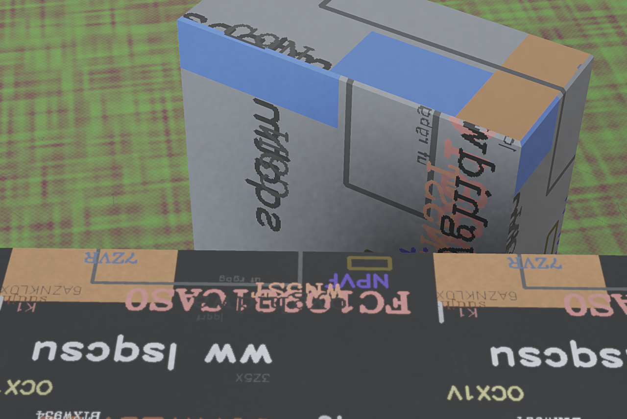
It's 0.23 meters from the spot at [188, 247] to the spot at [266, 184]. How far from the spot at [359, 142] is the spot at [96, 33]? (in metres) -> 0.43 meters
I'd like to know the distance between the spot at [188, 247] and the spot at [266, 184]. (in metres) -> 0.23 meters
